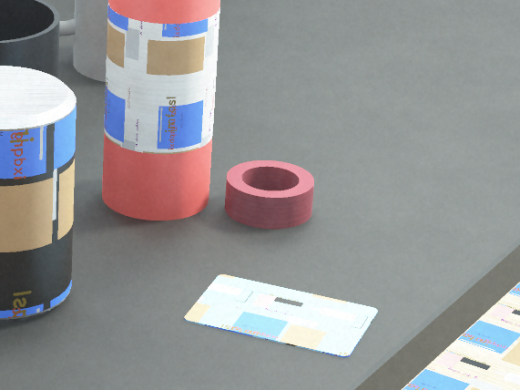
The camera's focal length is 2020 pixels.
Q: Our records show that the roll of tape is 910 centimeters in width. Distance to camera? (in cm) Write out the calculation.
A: 910 centimeters can't be right, so I'll go by the picture.
Actual span ~ 4.8 cm
Edge pixels: (225, 194), (312, 194)
Span in pixels = 312 - 225 = 87 px
Distance = focal length * actual span / span in pixels = 2020 * 4.8 / 87 = 111.4 cm
